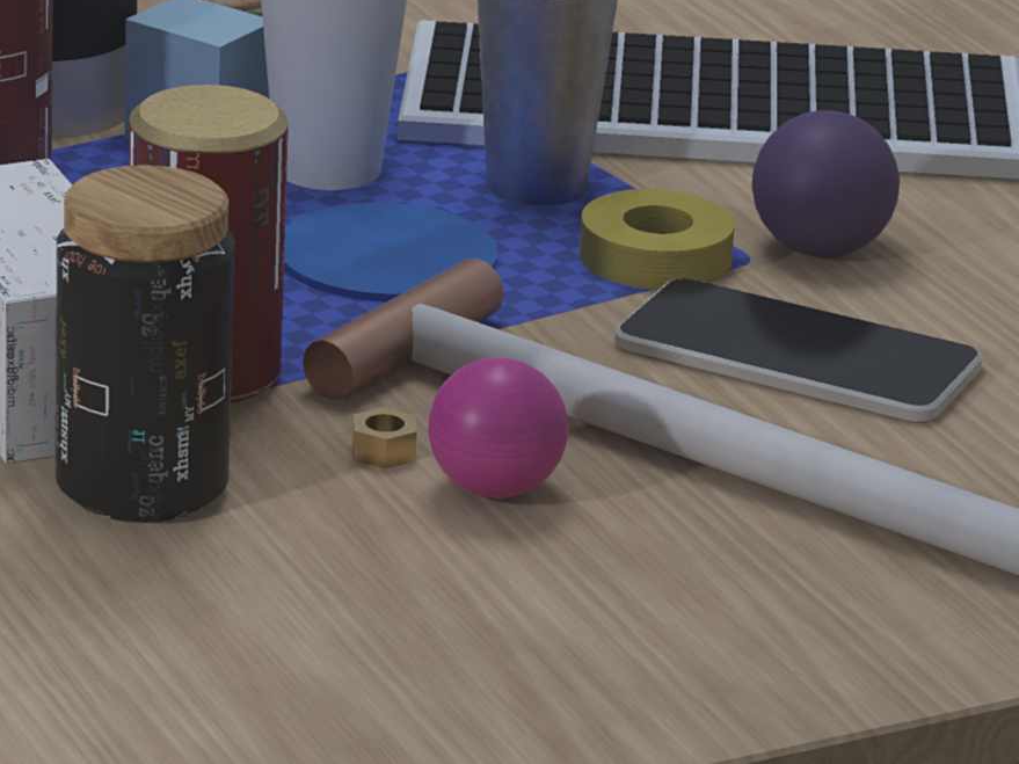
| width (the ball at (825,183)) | 0.07 metres |
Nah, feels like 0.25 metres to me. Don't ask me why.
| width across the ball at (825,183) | 0.07 metres |
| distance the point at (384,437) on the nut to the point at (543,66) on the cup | 0.28 metres |
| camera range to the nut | 1.81 metres |
